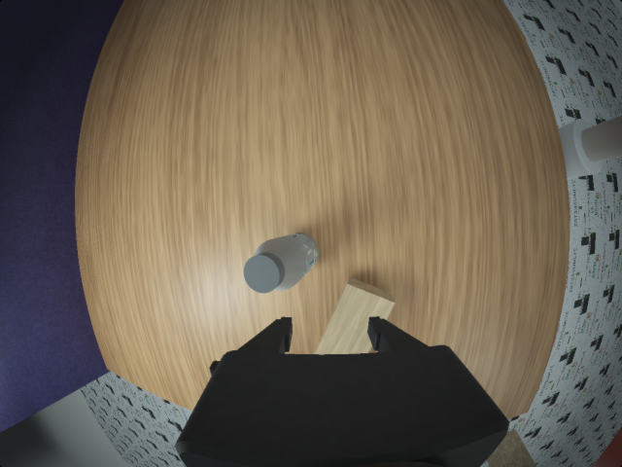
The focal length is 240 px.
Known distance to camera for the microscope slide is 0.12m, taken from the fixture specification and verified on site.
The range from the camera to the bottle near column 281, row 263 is 0.185m.
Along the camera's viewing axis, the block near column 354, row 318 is 0.253m out.
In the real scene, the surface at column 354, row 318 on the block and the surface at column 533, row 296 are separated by 0.267m, point to point.
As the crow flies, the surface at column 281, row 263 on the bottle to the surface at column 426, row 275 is 0.182m.
